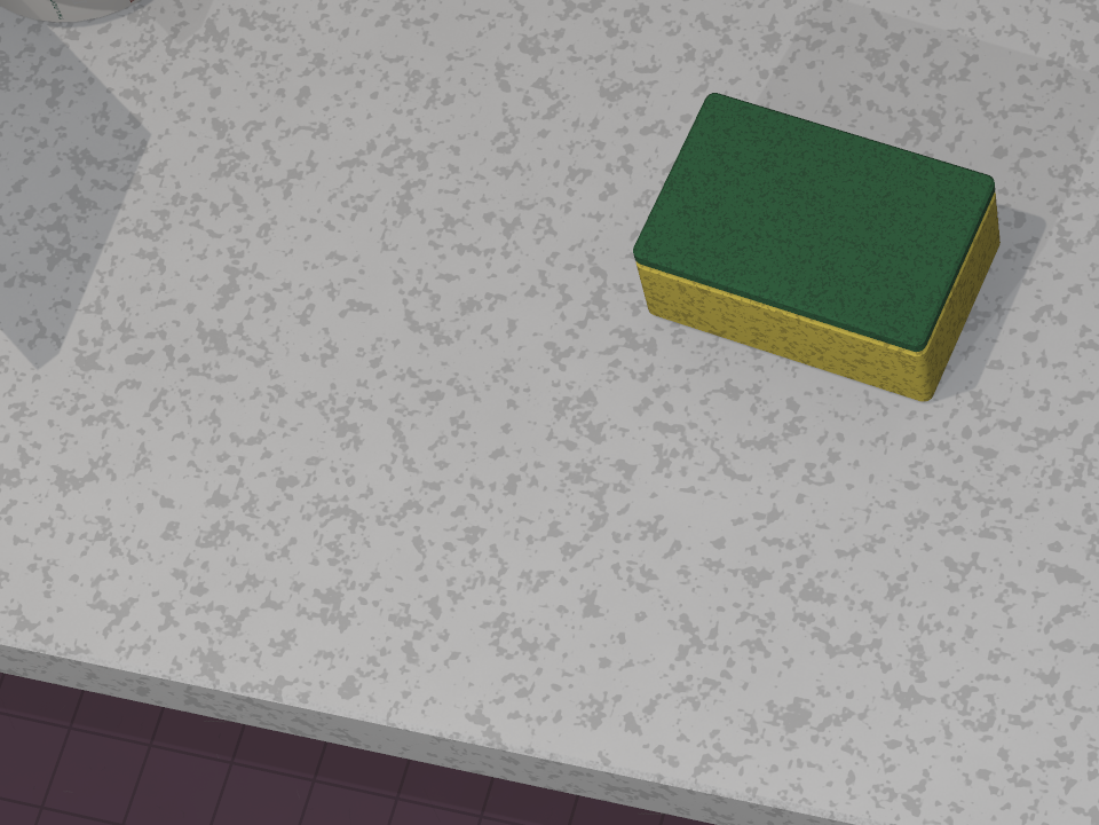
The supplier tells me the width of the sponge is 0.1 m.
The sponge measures 0.1 m across.
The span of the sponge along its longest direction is 0.14 m.
